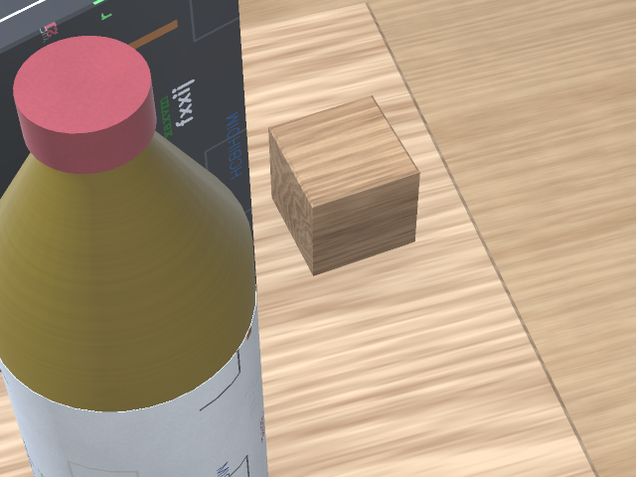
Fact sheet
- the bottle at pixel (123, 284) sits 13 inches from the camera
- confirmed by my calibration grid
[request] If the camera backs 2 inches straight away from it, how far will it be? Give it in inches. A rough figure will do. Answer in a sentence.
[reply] Going by the figure you gave, it's 15 inches.
